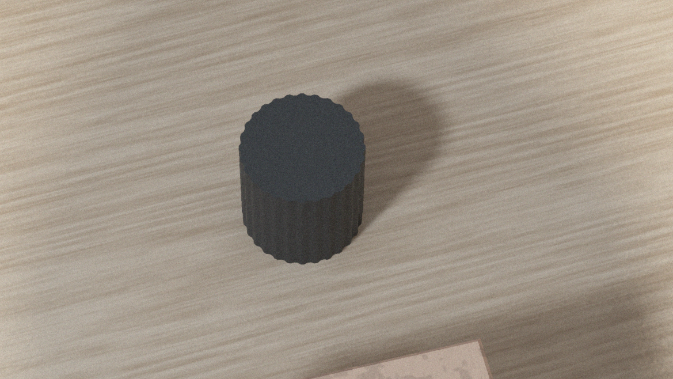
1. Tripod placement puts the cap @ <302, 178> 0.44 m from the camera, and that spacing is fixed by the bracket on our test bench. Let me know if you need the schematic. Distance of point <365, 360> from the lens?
Approx. 0.449 m
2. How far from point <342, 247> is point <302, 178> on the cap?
Approx. 0.025 m
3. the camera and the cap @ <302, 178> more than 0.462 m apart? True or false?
False
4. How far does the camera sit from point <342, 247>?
Approx. 0.46 m
